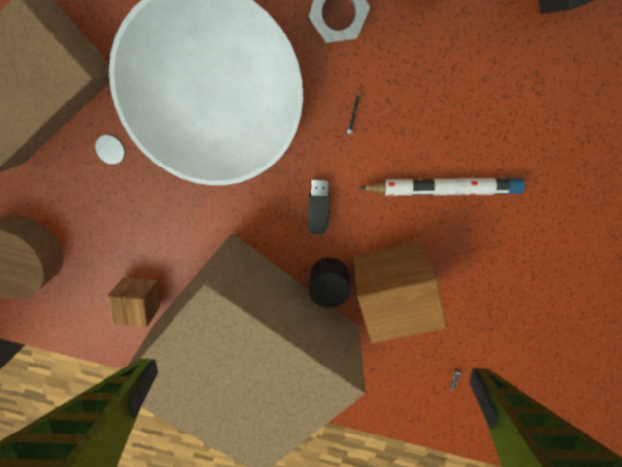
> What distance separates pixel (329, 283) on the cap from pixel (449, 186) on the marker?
Estimated: 114 mm.
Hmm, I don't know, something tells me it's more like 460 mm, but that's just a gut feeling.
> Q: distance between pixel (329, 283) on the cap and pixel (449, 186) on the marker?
About 114 mm apart.
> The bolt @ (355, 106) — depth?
Close to 279 mm.
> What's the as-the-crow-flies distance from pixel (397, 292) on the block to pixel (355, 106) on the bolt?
About 130 mm, straight-line.
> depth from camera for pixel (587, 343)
Roughly 360 mm.
